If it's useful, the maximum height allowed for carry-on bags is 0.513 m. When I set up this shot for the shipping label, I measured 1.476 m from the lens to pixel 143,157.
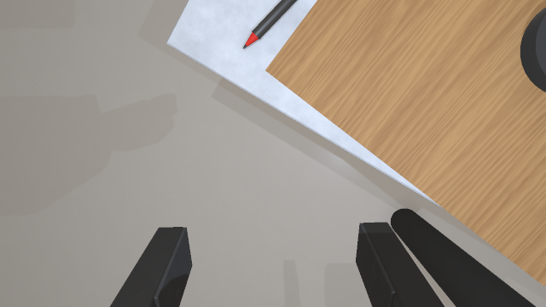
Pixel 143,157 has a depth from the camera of 1.476 m.
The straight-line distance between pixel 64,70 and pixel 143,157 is 0.591 m.
